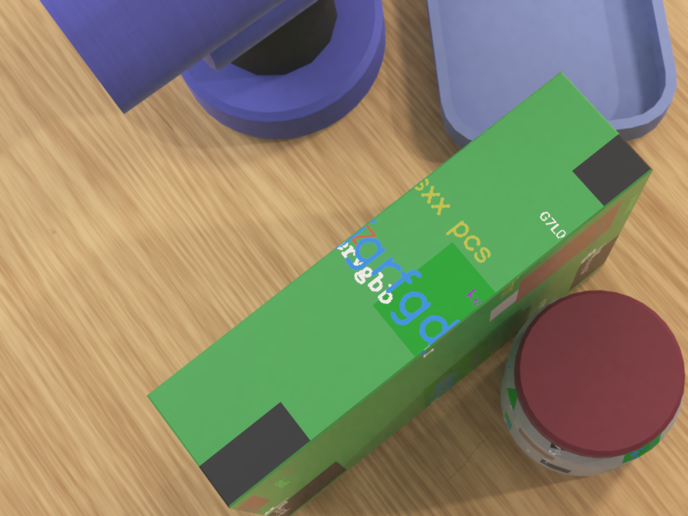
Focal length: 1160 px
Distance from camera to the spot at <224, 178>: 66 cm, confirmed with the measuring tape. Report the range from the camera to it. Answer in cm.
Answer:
66 cm.
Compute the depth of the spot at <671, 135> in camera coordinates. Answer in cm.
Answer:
64.2 cm.
